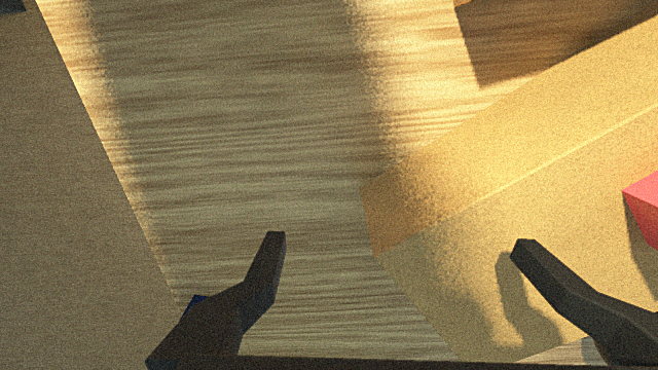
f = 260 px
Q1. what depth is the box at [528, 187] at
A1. 0.11 m

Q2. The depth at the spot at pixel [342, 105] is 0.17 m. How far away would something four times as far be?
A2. 0.68 m

